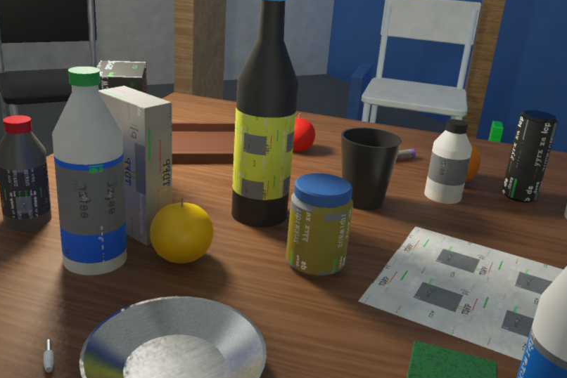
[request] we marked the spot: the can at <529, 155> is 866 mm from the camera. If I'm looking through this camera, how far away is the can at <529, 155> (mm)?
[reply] 866 mm
